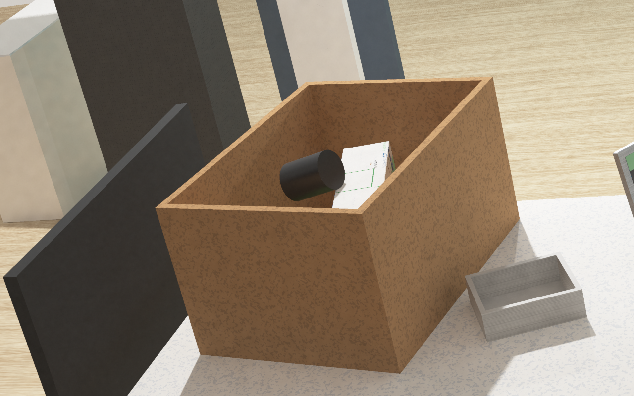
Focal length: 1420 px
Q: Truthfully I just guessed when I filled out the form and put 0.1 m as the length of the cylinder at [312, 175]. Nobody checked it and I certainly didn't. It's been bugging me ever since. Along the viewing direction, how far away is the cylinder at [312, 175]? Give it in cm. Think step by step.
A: True span ≈ 8.5 cm
Opposite edges: (281, 186), (343, 165)
Span in the image = √((343 − 281)² + (186 − 165)²) = 65 px
Depth = focal length × true span ÷ span in the image = 1420 × 8.5 ÷ 65 = 185.7 cm
